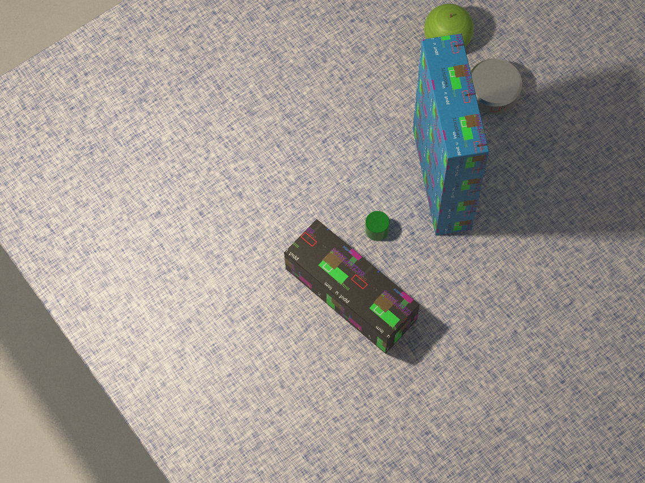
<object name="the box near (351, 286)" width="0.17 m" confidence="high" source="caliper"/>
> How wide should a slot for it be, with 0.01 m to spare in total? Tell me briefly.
That comes to 0.18 m.
